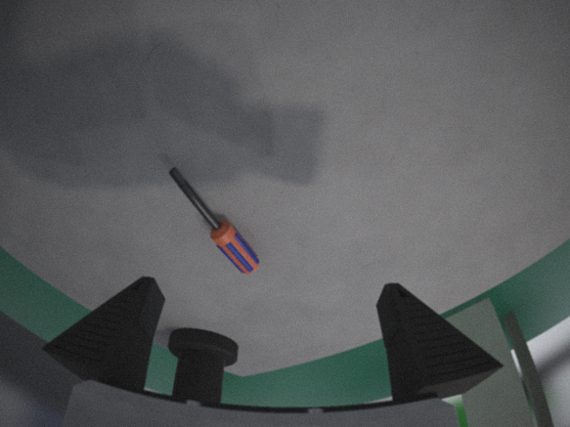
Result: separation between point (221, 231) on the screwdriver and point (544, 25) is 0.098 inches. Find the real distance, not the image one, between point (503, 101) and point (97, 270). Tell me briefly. ~13.8 inches
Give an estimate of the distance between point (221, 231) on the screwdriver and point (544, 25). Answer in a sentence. I think there's been a mix-up: it looks like 9.2 inches, not 0.098 inches.
